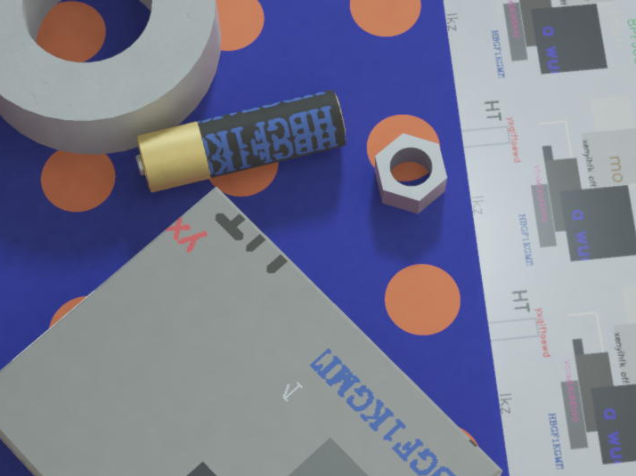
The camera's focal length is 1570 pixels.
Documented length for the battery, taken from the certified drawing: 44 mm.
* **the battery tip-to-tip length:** 44 mm
